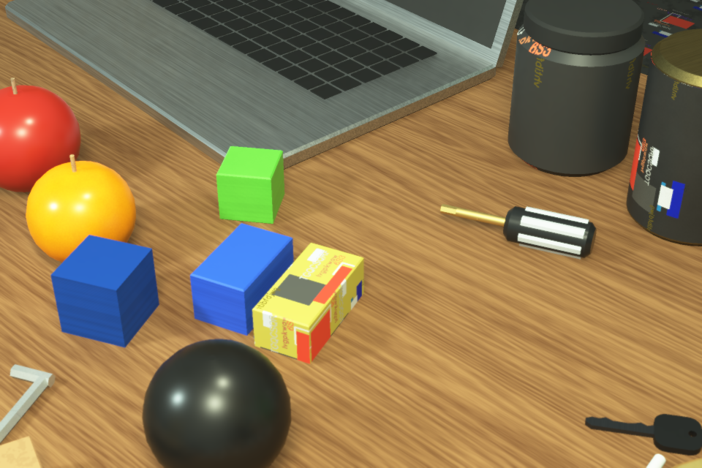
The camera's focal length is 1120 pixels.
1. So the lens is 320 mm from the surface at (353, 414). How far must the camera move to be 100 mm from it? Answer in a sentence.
That would be 220 mm.
